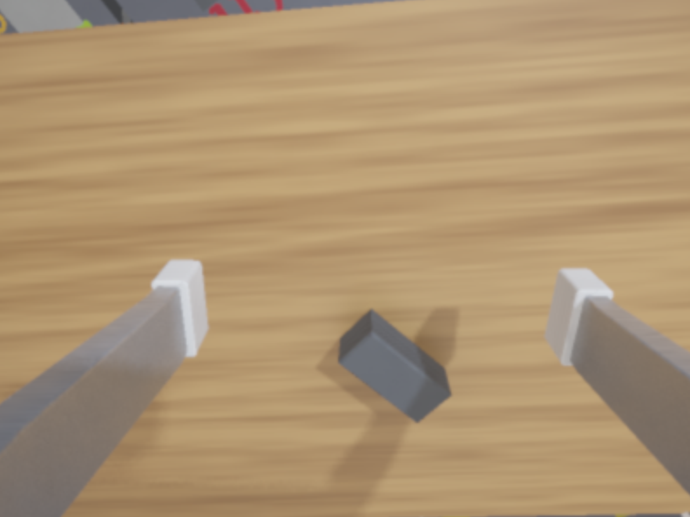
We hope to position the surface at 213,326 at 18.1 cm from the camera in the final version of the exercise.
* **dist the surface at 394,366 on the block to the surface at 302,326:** 4.6 cm
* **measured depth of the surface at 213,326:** 22.2 cm
